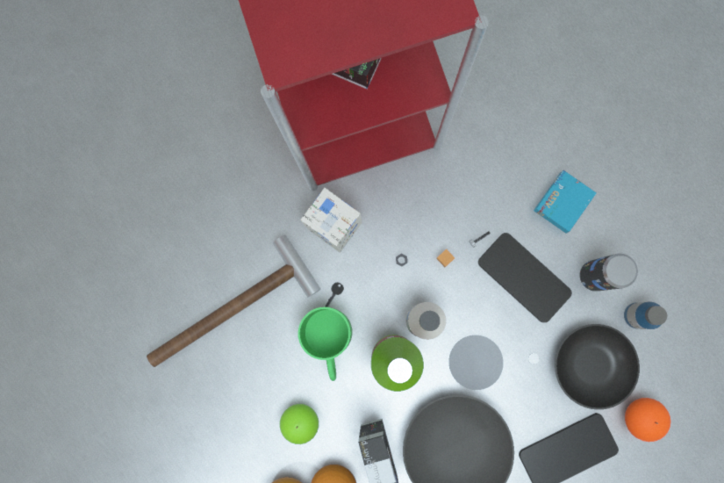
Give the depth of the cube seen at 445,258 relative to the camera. Somewhere near 1.2 m.
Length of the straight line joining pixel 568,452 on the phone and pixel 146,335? Estimated: 0.73 m.
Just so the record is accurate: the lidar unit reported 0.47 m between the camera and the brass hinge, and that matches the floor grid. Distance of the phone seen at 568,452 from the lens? About 1.18 m from the camera.
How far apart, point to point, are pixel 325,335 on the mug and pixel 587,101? approx 0.61 m
